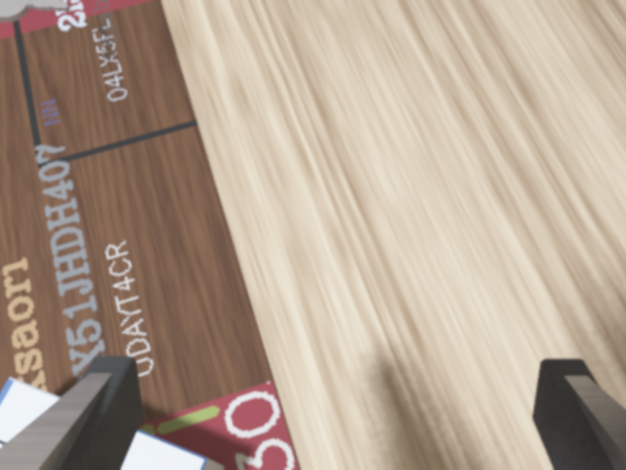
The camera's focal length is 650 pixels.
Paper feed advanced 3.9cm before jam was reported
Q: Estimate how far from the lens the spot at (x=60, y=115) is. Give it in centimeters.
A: 31.9cm
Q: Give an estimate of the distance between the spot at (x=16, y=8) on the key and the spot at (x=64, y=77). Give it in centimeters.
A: 5.2cm
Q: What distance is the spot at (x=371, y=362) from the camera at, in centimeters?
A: 26.4cm
